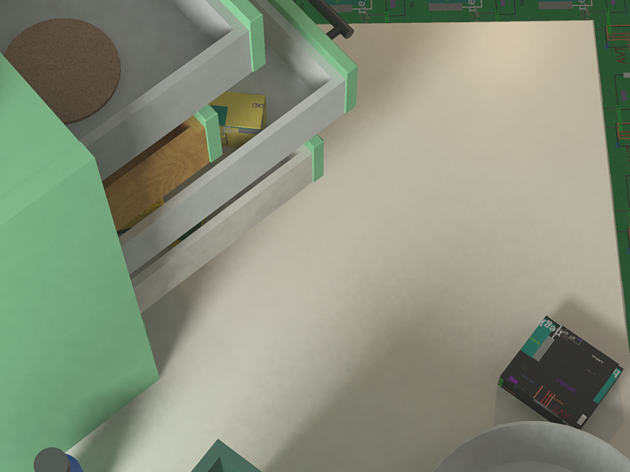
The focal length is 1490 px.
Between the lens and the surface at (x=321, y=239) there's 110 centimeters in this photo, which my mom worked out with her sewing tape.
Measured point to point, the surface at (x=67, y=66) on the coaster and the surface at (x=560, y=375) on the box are 41 centimeters apart.
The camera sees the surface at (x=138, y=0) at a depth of 86 centimeters.
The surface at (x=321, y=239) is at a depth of 110 centimeters.
